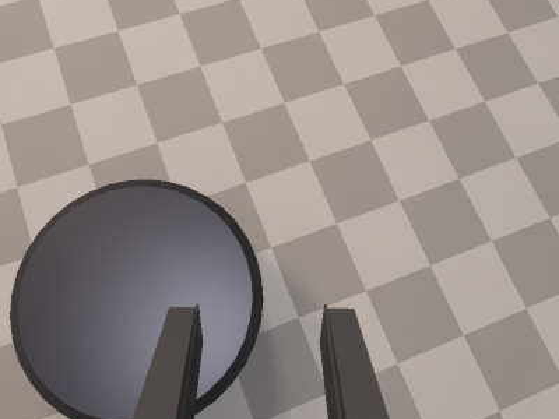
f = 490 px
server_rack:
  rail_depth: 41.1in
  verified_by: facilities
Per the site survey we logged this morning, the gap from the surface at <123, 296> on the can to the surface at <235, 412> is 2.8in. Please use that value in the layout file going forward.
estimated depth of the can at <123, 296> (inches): 6.9
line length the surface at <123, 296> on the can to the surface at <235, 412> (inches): 2.8
